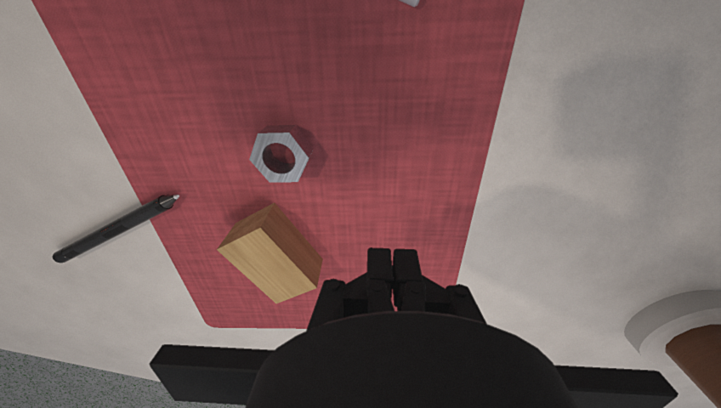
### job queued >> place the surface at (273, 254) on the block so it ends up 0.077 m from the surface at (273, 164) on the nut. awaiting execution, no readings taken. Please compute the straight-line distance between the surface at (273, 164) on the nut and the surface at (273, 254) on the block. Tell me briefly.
My estimate is 0.062 m.

